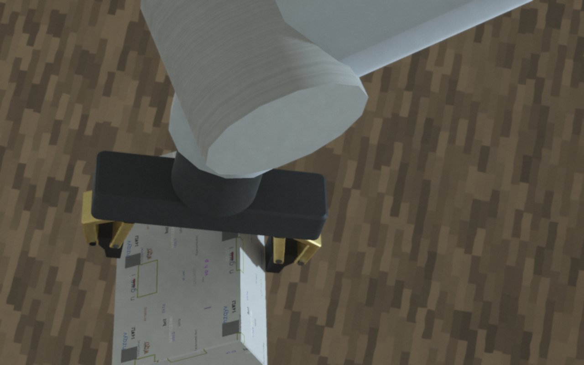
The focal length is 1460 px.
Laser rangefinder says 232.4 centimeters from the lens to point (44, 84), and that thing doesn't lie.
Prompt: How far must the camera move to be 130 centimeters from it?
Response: 102.4 centimeters.

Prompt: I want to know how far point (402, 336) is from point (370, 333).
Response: 4.7 centimeters.

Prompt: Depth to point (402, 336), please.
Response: 213.8 centimeters.

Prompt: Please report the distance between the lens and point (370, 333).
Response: 214.4 centimeters.

